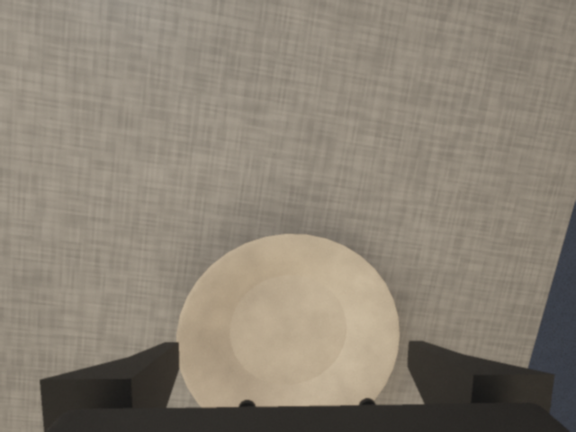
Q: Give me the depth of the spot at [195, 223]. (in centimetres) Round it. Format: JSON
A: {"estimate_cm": 23}
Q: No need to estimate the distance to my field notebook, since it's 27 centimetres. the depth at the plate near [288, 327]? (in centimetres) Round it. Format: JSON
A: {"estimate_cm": 24}
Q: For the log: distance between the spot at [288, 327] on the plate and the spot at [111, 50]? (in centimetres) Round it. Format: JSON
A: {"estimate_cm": 23}
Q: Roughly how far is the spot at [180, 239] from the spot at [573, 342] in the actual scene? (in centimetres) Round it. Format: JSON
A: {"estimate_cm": 145}
